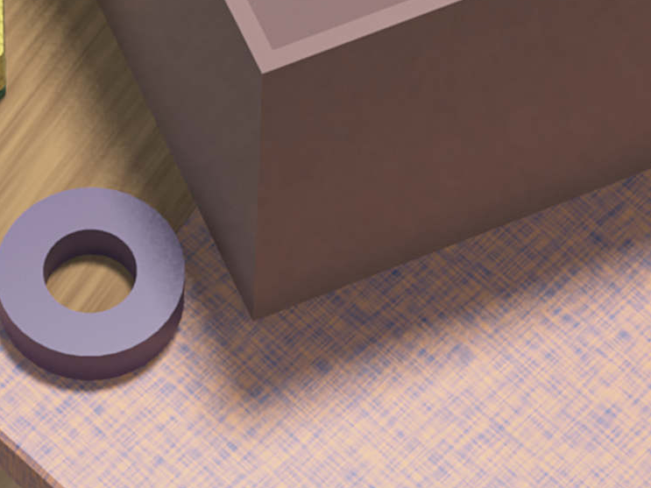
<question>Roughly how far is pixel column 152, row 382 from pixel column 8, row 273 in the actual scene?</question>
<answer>0.06 m</answer>
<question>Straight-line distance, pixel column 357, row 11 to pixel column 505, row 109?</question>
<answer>0.13 m</answer>
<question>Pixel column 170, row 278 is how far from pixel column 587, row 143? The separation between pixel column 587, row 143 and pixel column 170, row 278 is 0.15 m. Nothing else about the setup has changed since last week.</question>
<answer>0.15 m</answer>
